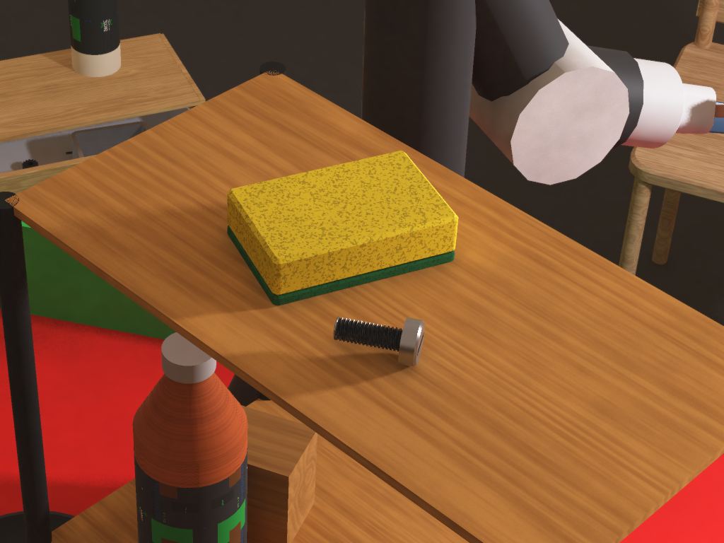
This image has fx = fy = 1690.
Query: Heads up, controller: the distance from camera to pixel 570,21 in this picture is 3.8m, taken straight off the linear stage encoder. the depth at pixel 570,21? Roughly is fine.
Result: 3.8m
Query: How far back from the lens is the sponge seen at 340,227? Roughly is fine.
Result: 0.85m
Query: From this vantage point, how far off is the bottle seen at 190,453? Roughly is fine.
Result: 0.94m
